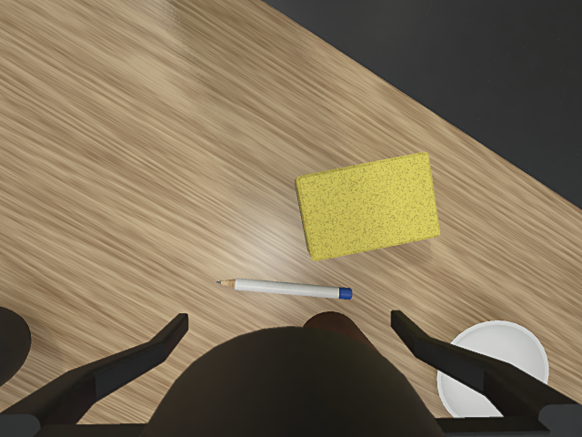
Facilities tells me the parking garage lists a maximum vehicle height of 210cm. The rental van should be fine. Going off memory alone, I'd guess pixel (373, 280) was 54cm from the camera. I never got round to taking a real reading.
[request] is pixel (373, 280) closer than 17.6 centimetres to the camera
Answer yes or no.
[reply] No
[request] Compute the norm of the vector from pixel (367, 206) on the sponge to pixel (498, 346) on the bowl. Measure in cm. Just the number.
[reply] 15.7
